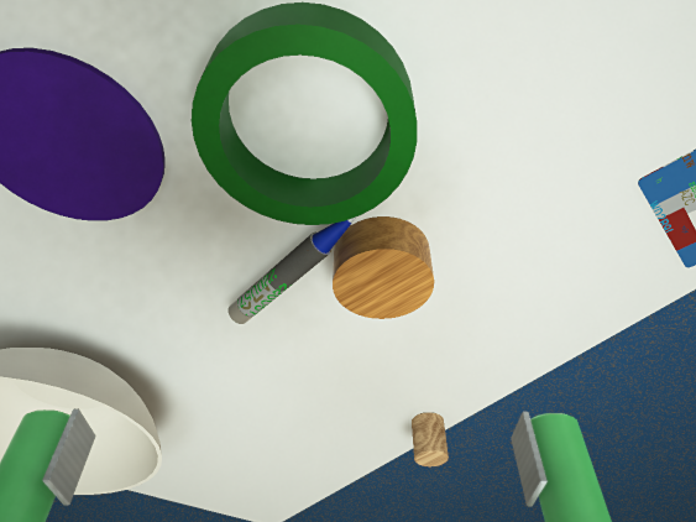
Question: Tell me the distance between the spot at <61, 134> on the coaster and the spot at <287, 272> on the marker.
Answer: about 13.4cm

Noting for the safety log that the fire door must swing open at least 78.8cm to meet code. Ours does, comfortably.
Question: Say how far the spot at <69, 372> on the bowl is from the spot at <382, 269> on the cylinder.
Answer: about 21.5cm

